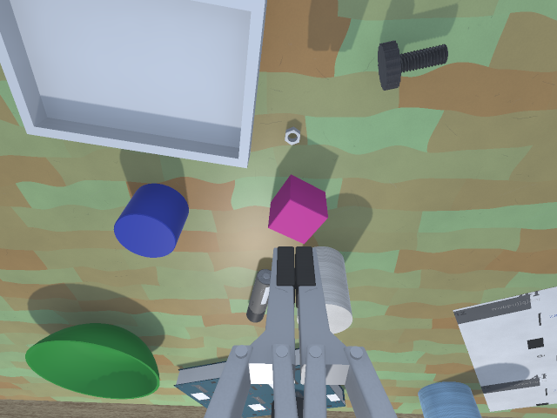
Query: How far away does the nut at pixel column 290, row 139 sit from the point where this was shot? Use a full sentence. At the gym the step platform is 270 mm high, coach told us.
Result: The nut at pixel column 290, row 139 is at a depth of 214 mm.
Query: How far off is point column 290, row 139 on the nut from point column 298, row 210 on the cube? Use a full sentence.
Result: The 3D distance between point column 298, row 210 on the cube and point column 290, row 139 on the nut comes to 47 mm.
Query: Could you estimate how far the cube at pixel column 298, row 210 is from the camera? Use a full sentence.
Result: The depth of the cube at pixel column 298, row 210 is 216 mm.
